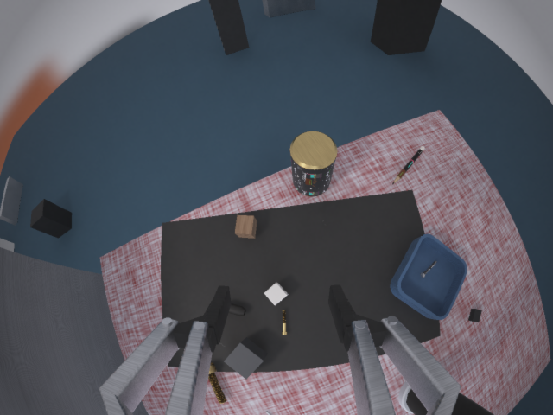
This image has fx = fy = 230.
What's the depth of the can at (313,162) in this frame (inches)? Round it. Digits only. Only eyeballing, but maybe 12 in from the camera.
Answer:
13
